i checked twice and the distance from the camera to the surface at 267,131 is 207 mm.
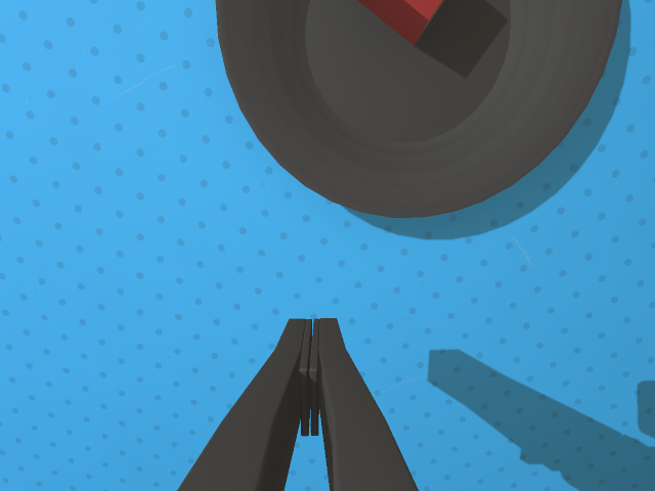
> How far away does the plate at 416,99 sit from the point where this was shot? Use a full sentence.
The plate at 416,99 is at a depth of 222 mm.
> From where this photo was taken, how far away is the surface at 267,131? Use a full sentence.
Measured from the camera, the surface at 267,131 is 207 mm away.
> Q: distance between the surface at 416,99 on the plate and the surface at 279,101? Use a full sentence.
The distance from the surface at 416,99 on the plate to the surface at 279,101 is 106 mm.
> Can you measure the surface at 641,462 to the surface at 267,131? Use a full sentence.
The vector from the surface at 641,462 to the surface at 267,131 has a length of 491 mm.
